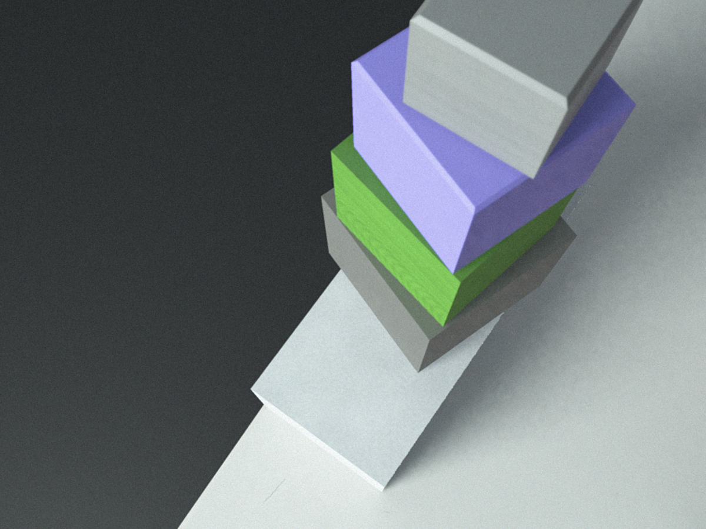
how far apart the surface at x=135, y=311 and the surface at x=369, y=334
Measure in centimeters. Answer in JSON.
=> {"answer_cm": 78.6}
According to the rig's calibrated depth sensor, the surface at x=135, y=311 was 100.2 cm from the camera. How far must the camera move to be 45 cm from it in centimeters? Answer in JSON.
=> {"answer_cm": 55.2}
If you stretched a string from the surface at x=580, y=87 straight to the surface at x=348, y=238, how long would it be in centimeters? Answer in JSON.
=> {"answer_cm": 11.8}
